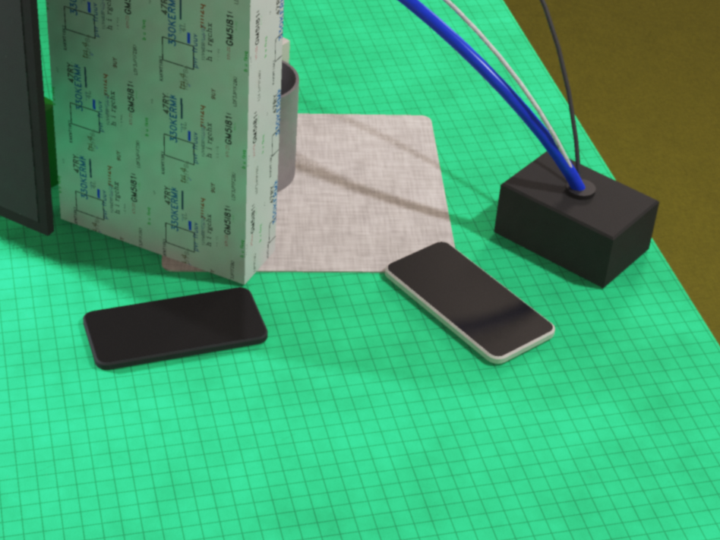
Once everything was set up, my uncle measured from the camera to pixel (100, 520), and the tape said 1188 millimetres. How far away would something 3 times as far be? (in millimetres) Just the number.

3564

